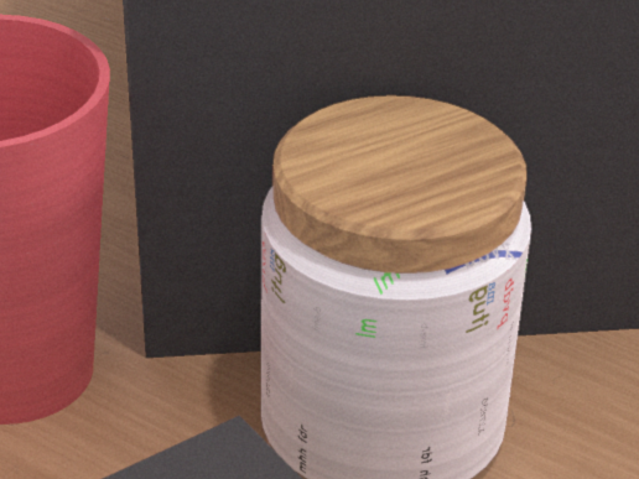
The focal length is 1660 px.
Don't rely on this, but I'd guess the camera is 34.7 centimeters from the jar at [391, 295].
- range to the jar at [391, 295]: 45.2 centimeters
